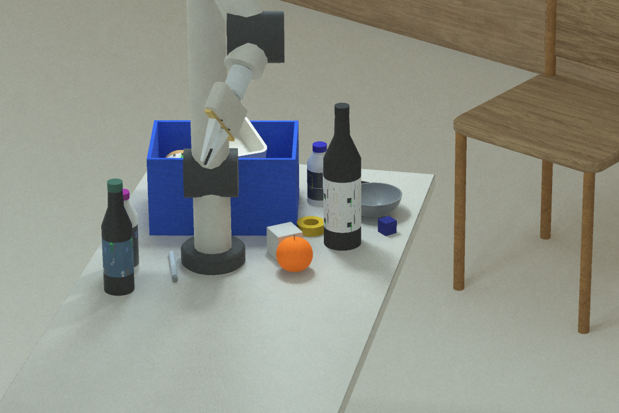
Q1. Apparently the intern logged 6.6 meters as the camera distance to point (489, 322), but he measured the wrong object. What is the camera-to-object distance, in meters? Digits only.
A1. 6.81

